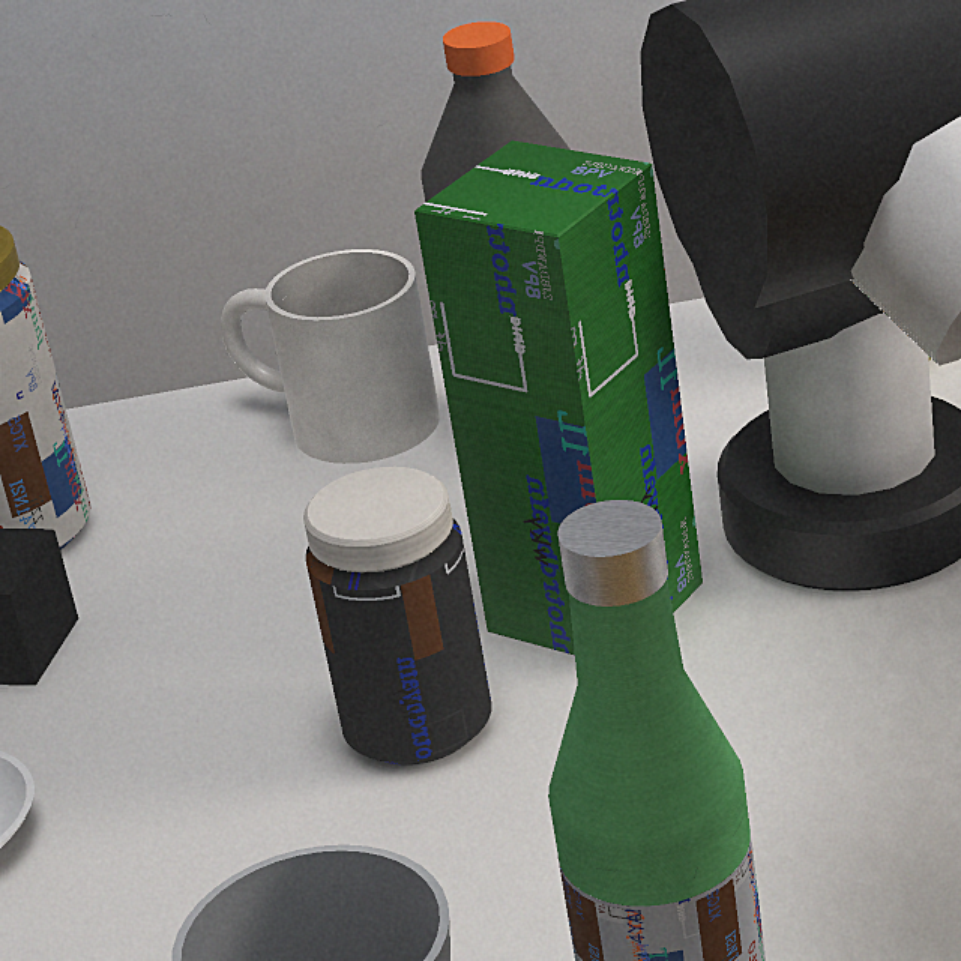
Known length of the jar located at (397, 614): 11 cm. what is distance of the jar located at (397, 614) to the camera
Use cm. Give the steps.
Physical size ≈ 11.0 cm, as given
Edge pixels: (368, 469), (426, 762)
Apparent size = sqrt((426 - 368)^2 + (762 - 469)^2) = 299 px
Focal length ≈ 2660 px
Distance = focal length * physical size / apparent size = 2660 * 11.0 / 299 = 97.9 cm
